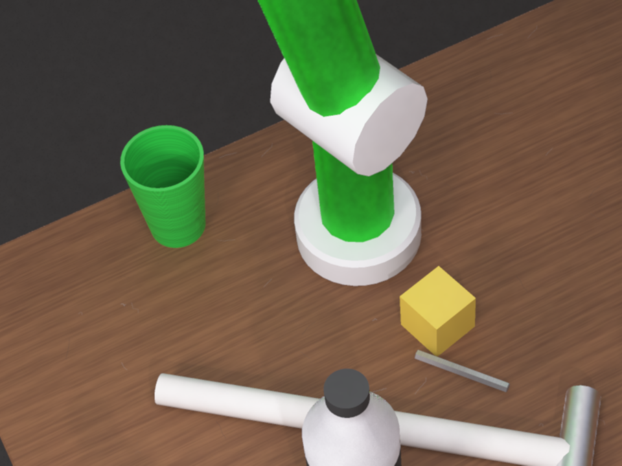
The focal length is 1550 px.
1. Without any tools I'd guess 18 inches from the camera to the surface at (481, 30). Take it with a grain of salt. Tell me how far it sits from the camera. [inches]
97.6 inches
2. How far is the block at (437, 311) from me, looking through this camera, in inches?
48.1 inches
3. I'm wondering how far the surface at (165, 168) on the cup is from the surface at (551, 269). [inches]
13.2 inches
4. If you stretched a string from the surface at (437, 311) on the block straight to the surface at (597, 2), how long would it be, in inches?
15.9 inches
